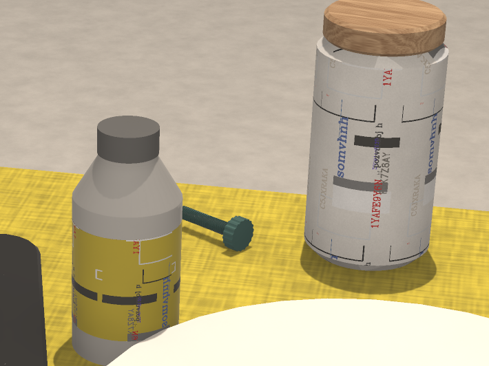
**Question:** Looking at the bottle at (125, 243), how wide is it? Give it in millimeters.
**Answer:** 53 millimeters

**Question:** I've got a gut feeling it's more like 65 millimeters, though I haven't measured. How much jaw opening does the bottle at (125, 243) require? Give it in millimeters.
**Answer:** 53 millimeters

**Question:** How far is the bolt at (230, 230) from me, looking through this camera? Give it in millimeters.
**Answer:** 958 millimeters

